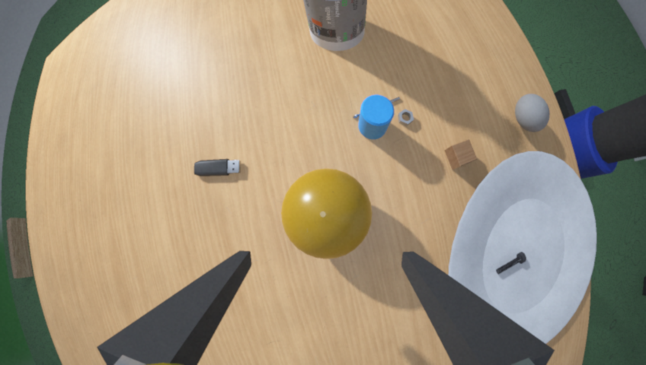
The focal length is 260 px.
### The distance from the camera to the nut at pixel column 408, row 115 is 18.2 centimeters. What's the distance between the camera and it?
18.2 centimeters

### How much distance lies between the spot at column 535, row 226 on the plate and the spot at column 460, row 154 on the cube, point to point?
around 9.8 centimeters

